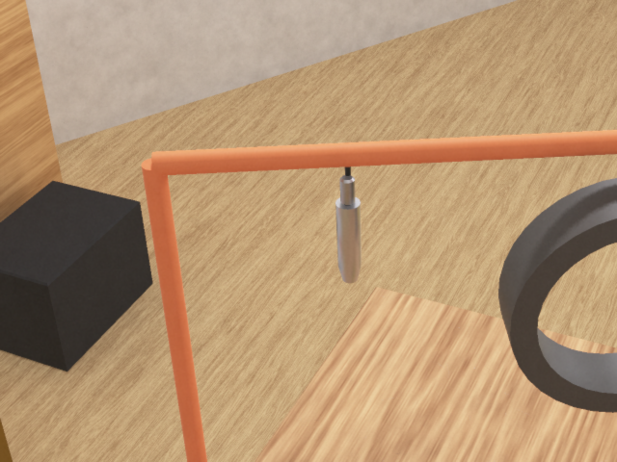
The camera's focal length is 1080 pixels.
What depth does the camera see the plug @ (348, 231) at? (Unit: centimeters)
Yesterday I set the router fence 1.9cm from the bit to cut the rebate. 39.9cm.
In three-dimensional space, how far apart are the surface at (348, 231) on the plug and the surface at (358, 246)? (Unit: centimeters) 0.9cm.
